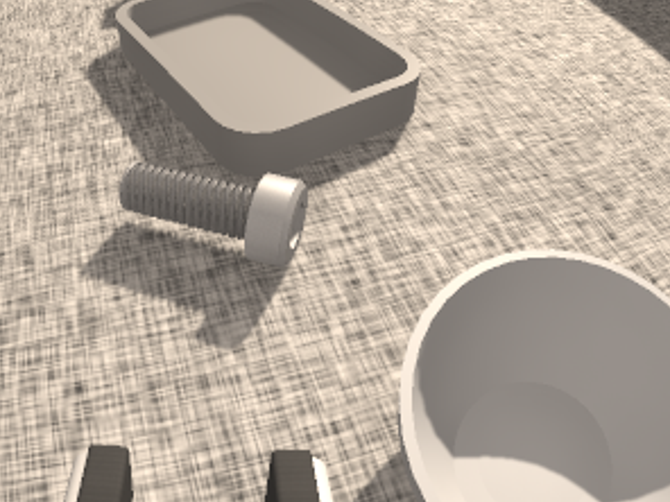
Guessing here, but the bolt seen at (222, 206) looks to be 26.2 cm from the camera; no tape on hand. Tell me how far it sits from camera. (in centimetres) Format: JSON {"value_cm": 19.5}
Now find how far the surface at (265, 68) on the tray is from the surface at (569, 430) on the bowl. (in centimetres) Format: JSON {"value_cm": 22.1}
